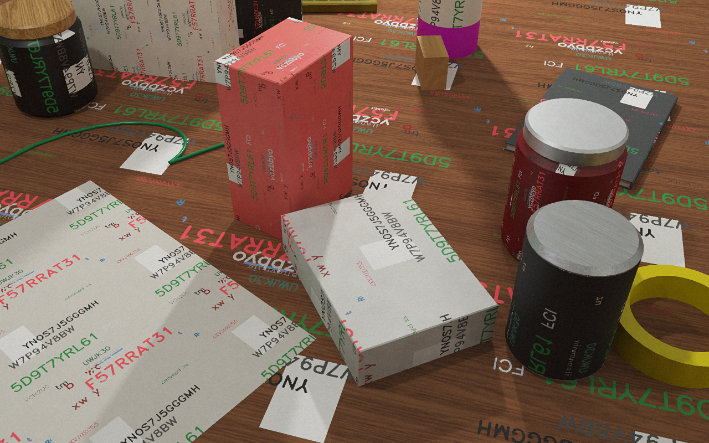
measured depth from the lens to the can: 45.3 centimetres
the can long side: 12.6 centimetres
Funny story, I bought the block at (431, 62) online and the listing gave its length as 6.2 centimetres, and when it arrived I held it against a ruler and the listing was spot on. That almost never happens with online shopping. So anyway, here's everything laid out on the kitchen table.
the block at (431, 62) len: 6.2 centimetres
